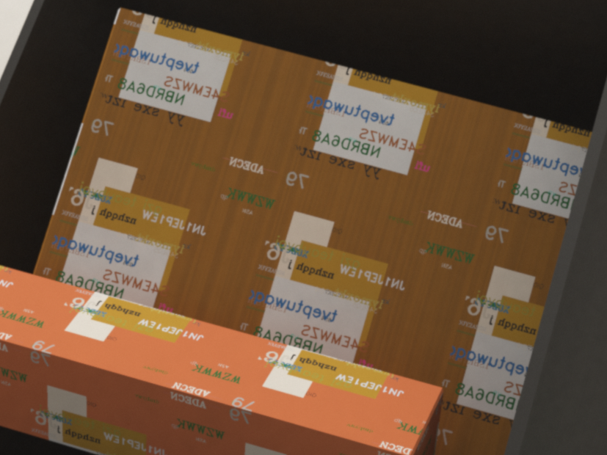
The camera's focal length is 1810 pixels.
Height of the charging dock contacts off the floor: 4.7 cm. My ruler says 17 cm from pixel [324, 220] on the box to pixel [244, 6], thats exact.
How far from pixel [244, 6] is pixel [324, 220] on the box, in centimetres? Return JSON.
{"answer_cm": 17}
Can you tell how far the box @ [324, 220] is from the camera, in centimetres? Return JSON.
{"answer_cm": 81.1}
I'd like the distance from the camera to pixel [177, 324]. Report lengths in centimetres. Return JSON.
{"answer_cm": 78.1}
